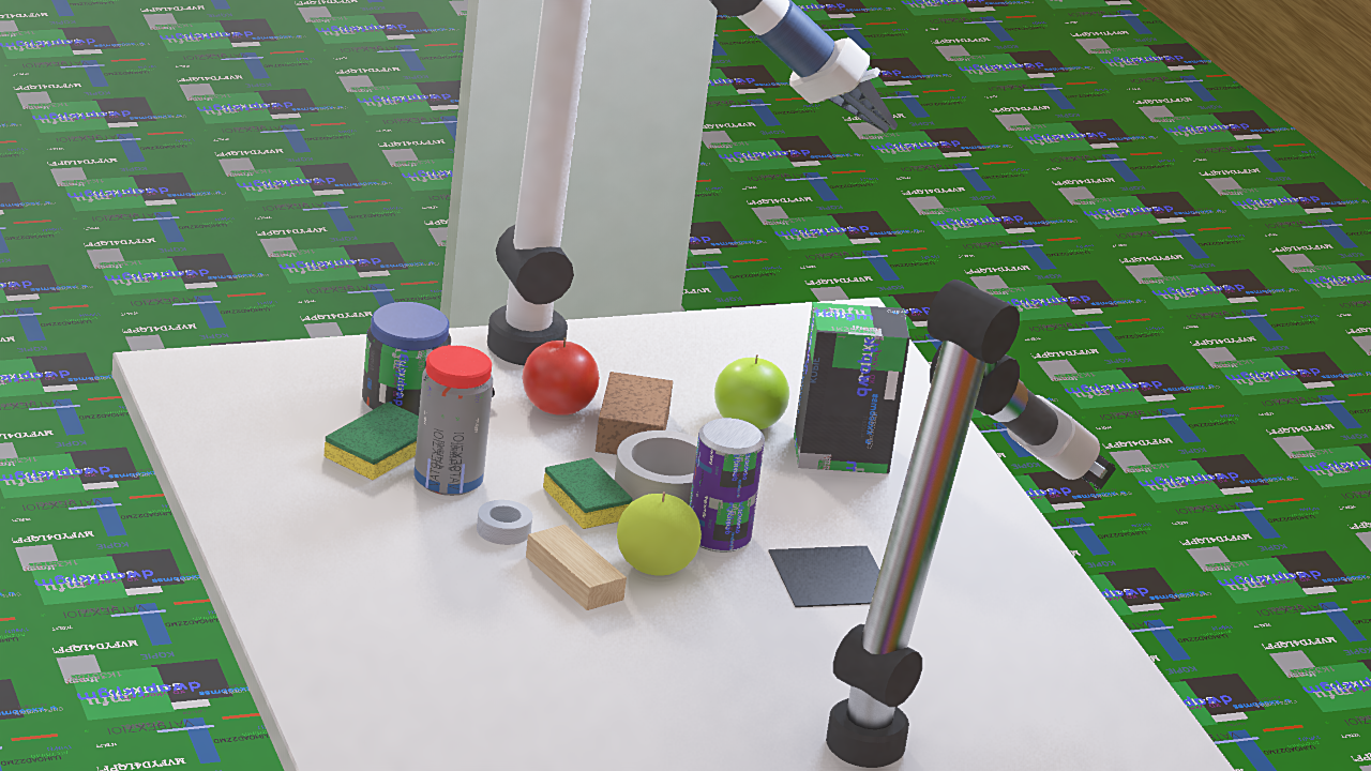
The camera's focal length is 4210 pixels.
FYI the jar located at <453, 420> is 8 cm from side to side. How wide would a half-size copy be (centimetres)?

4 cm

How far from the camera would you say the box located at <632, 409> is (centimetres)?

501 cm

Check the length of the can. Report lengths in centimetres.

15 cm

